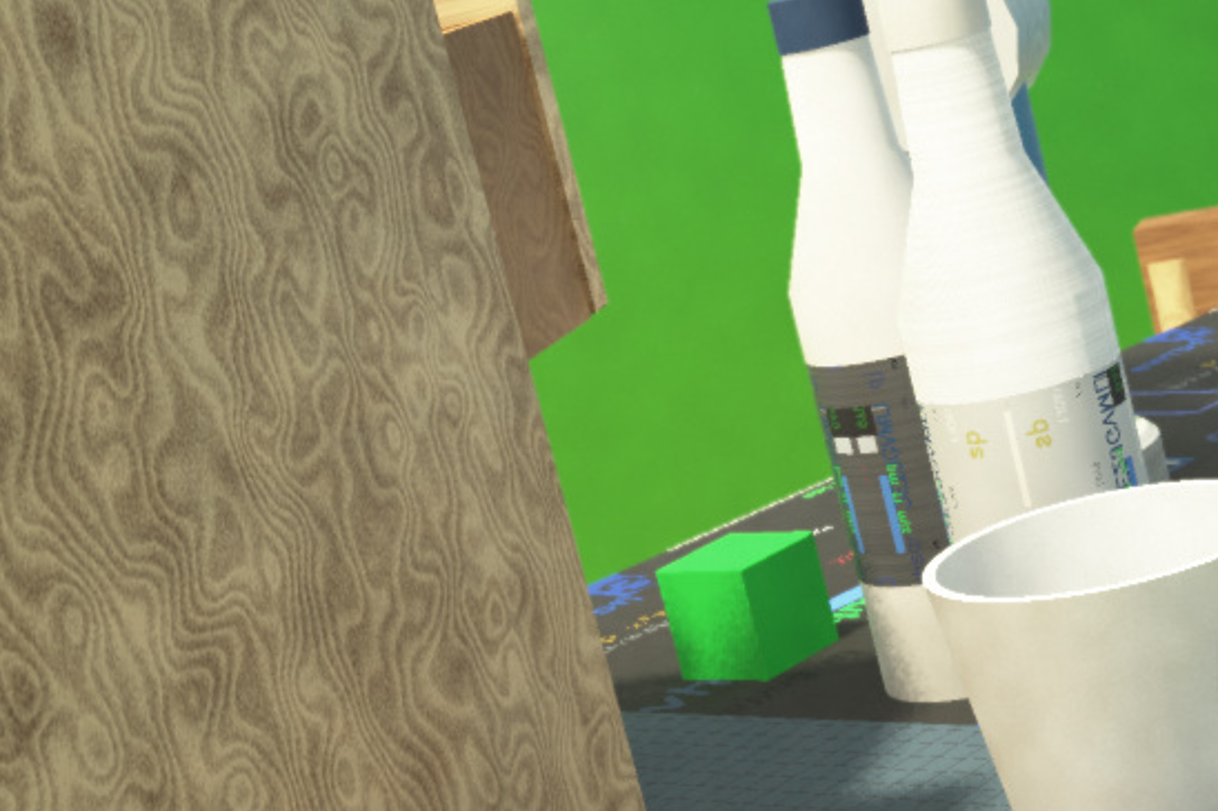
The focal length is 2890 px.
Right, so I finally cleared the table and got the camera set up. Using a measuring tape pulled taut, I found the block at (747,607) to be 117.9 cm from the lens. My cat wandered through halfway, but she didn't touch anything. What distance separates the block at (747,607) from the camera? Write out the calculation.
Distance ≈ 117.9 cm (your figure)
Answer: 117.9 cm
